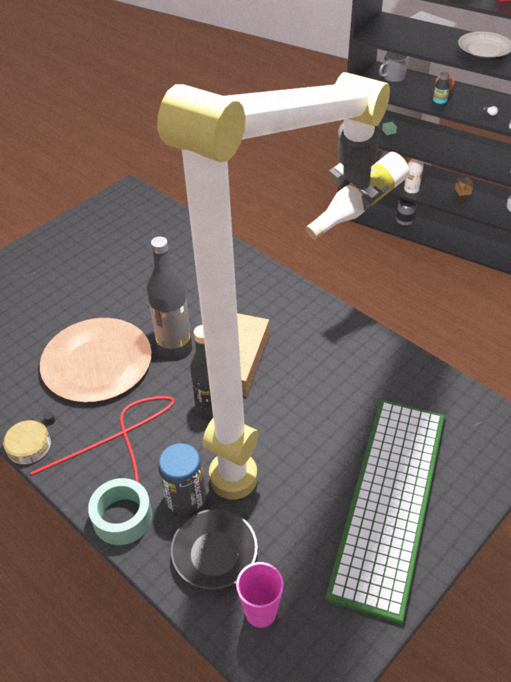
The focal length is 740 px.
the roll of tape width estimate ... 0.1 meters
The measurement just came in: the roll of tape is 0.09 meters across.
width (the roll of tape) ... 0.09 meters
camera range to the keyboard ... 1.14 meters
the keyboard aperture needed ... 0.11 meters
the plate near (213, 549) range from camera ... 1.12 meters
